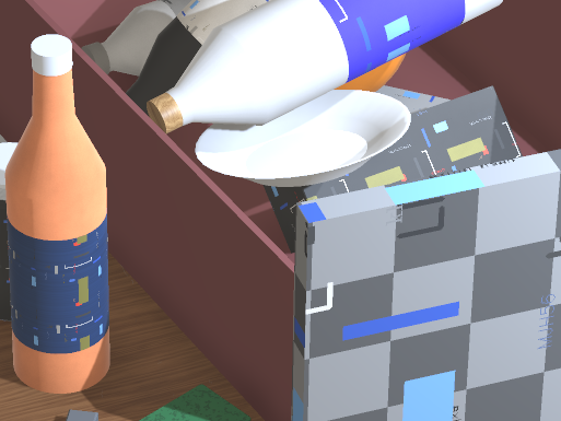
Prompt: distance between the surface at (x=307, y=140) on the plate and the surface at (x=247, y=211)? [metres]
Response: ~0.11 metres

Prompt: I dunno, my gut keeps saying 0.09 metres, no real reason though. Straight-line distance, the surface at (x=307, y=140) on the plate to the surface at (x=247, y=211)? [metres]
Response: ~0.11 metres

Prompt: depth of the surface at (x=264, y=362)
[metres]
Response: ~2.55 metres

